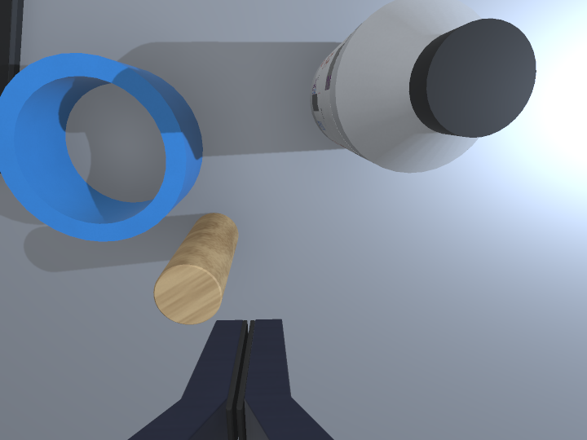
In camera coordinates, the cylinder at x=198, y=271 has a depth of 16.7 centimeters.
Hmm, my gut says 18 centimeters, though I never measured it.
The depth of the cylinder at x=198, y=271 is 16.7 centimeters.
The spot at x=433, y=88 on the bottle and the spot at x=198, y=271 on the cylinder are 12.3 centimeters apart.
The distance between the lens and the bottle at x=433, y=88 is 9.7 centimeters.
